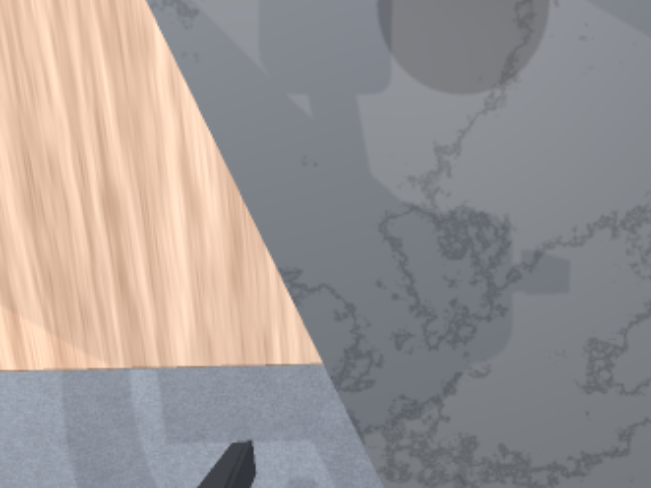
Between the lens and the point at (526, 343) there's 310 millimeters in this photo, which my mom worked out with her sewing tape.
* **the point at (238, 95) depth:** 299 millimeters
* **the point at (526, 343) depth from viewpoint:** 310 millimeters
